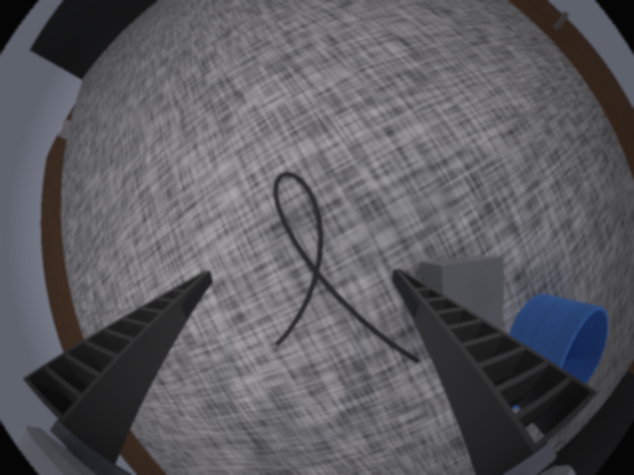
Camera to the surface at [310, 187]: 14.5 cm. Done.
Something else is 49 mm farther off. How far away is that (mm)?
194 mm
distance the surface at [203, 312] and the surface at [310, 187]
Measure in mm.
123 mm
